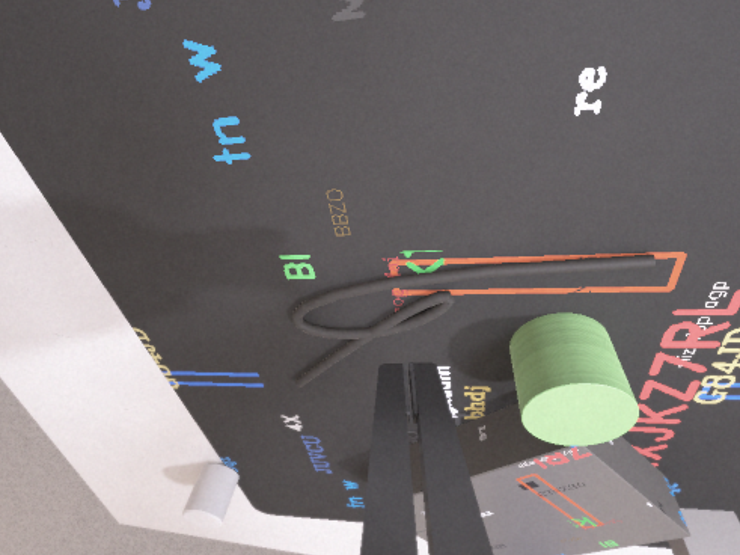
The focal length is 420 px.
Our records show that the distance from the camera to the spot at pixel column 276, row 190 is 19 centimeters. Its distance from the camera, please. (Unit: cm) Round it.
19 centimeters
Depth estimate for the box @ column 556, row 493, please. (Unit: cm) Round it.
Around 26 centimeters
